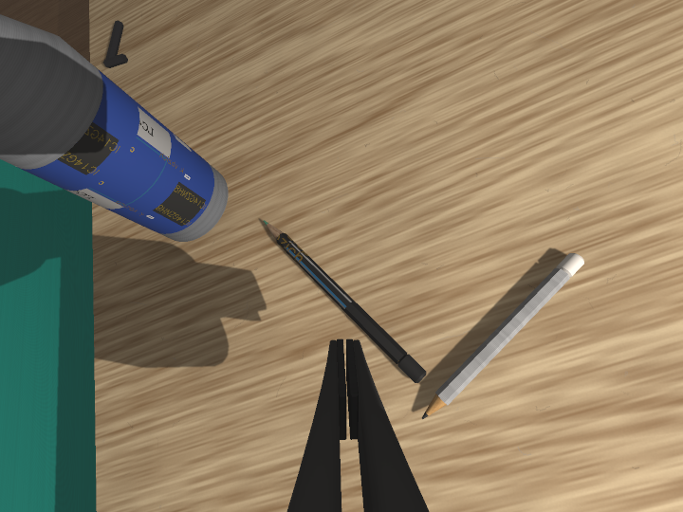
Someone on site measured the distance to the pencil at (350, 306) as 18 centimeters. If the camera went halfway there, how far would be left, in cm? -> 9cm.
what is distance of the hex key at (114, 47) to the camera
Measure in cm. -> 31.8cm.
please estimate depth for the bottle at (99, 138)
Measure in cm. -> 15.2cm.
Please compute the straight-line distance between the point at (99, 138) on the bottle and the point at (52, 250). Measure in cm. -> 59.8cm.
